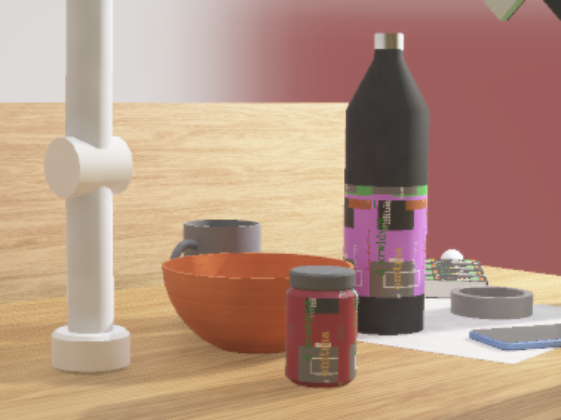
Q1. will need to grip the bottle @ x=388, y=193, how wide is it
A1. Roughly 3.3 inches.

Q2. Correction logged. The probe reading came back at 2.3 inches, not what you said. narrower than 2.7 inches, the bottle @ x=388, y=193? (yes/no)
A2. yes

